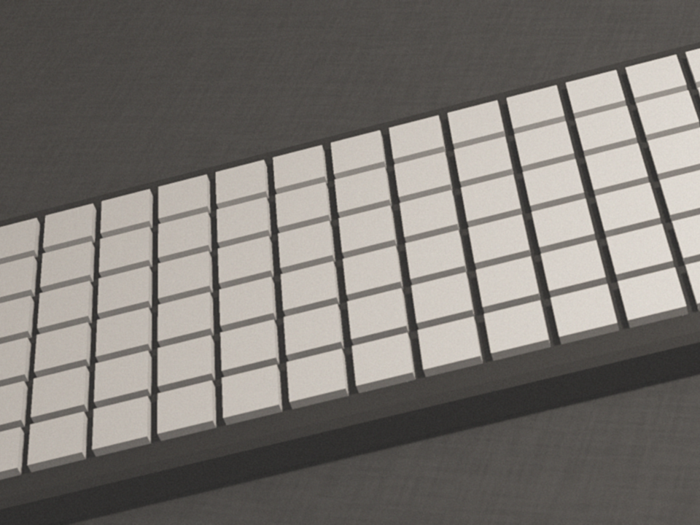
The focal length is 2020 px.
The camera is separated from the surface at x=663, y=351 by 54 centimeters.
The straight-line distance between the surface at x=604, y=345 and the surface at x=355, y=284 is 8 centimeters.
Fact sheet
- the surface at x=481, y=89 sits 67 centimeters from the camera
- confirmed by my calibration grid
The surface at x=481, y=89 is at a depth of 67 centimeters.
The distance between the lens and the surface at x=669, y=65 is 63 centimeters.
